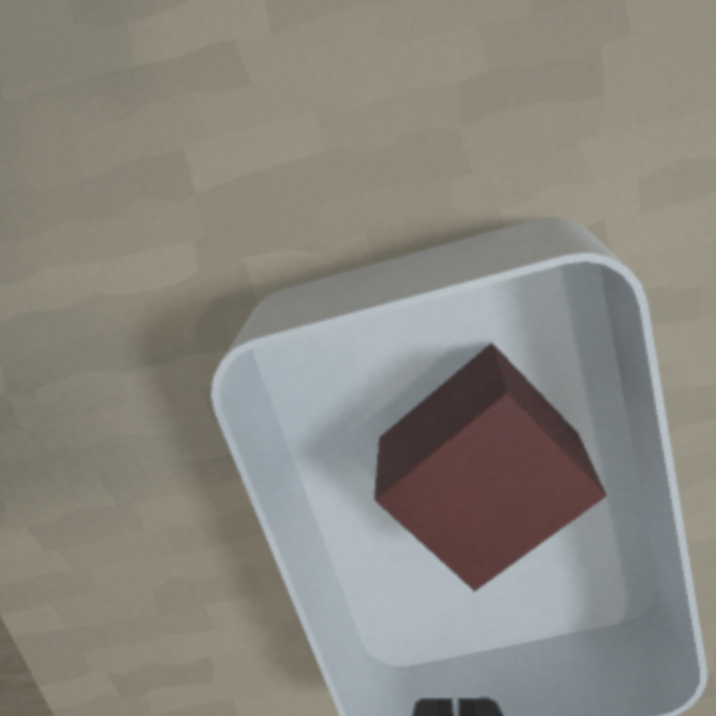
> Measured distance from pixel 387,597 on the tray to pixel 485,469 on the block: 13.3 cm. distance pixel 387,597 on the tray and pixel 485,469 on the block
13.3 cm
